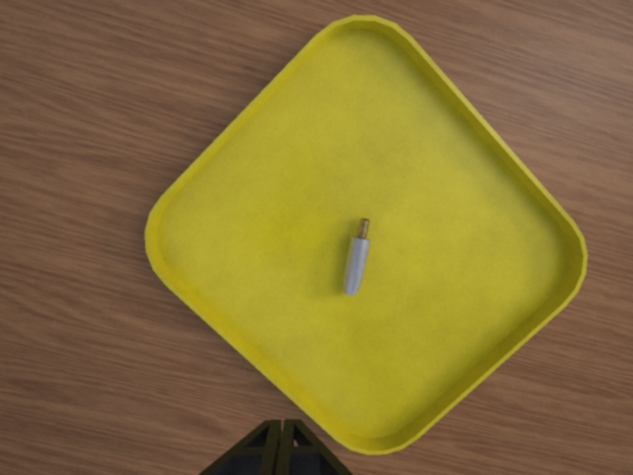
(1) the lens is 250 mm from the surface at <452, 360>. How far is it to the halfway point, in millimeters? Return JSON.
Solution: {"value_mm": 125}
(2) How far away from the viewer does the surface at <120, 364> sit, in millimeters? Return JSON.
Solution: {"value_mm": 247}
